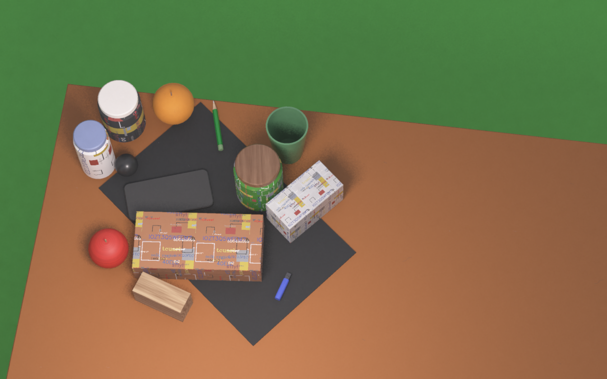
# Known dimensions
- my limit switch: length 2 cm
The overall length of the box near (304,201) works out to 14 cm.
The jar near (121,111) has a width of 8 cm.
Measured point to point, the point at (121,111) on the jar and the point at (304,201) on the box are 37 cm apart.
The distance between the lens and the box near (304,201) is 278 cm.
